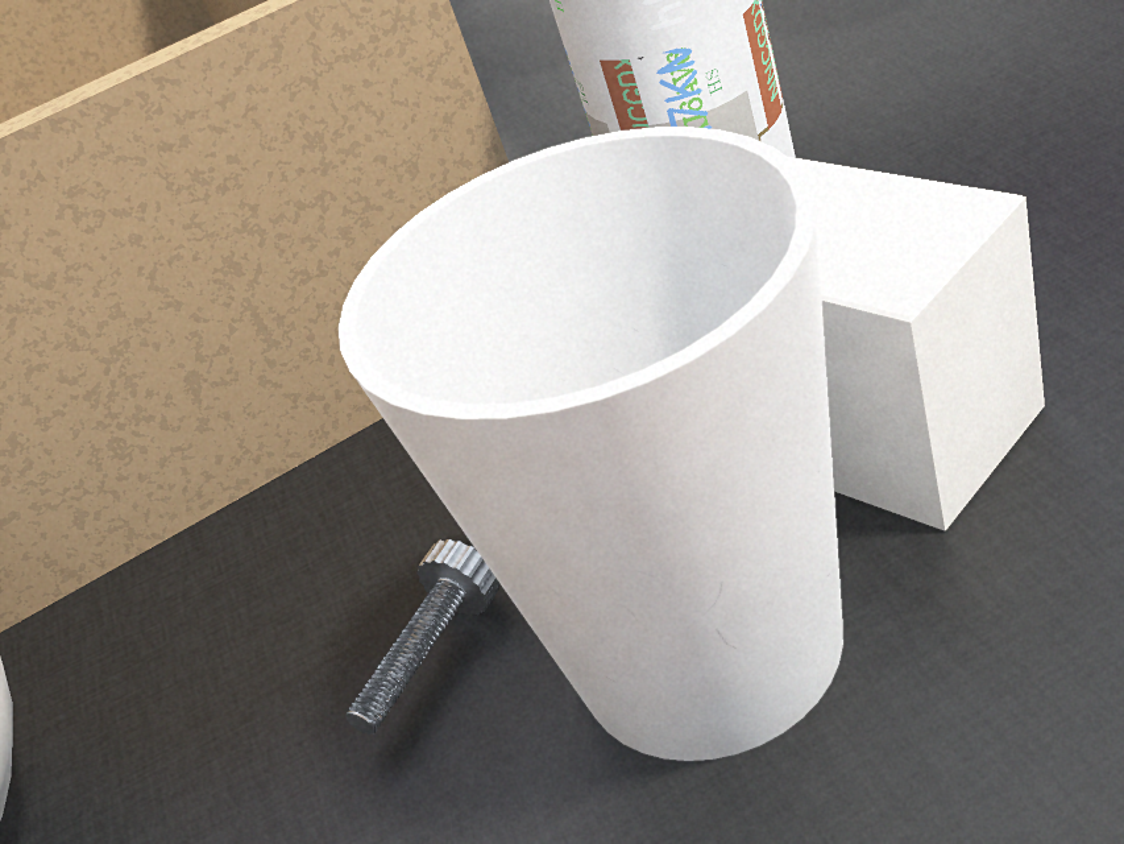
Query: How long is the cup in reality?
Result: 0.12 meters
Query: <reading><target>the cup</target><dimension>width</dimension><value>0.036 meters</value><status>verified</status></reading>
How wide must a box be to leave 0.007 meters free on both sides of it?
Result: 0.05 meters
